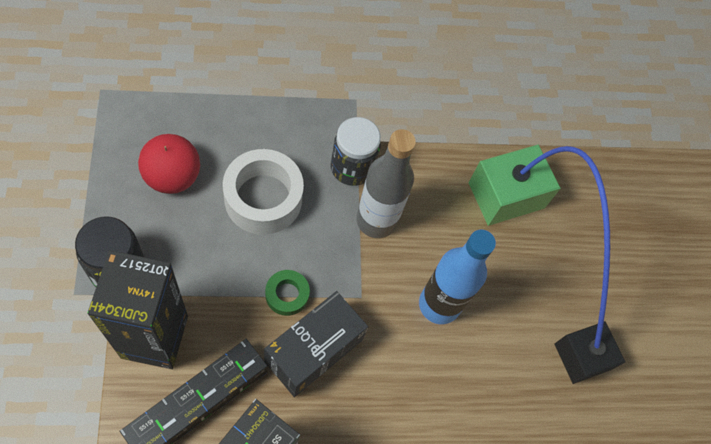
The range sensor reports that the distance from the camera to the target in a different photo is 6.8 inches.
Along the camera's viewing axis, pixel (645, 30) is 93.2 inches out.
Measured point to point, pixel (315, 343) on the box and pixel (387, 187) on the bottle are 8.4 inches apart.
